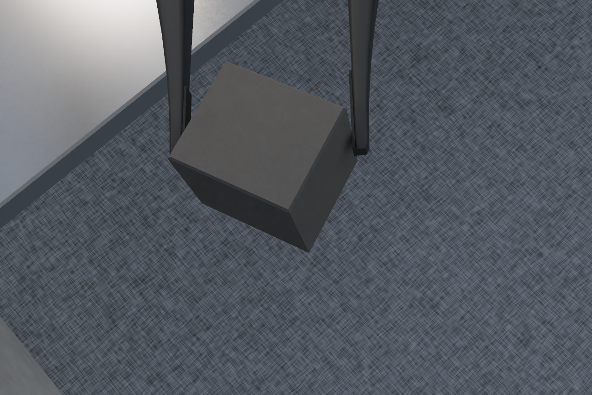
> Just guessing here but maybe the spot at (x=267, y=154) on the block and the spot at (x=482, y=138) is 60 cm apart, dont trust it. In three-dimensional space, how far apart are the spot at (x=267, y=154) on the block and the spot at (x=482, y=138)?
Close to 109 cm.
